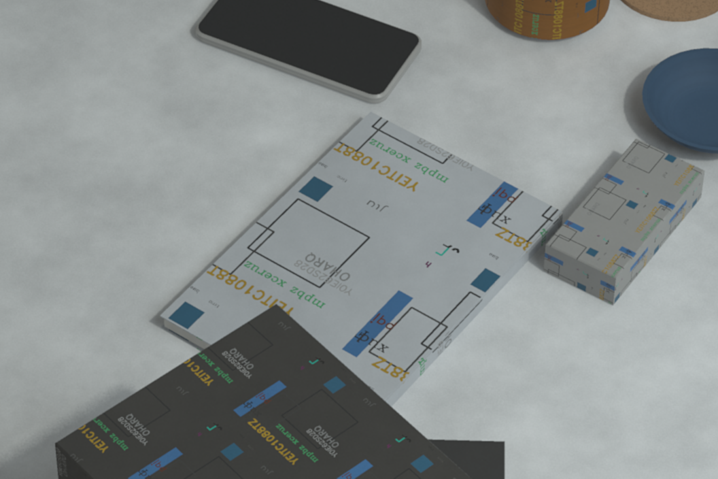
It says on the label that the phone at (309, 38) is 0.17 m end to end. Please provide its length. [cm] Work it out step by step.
True span ≈ 17.0 cm, as given
No estimate is needed, so the answer is 17.0 cm.
